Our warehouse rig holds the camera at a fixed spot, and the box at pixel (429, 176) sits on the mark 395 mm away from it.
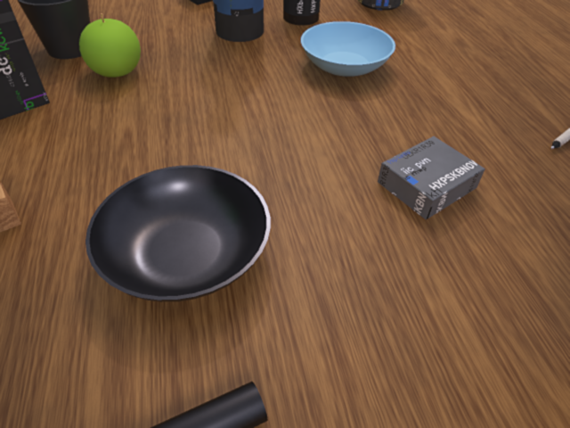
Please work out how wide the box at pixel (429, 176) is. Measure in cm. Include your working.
Depth ~ 39.5 cm (from the question)
Edges: (402, 152), (459, 197)
Span in pixels = sqrt((459 - 402)**2 + (197 - 152)**2) = 73 px
Focal length ~ 450 px
Physical span = depth * span in pixels / focal length = 39.5 * 73 / 450 = 6.4 cm
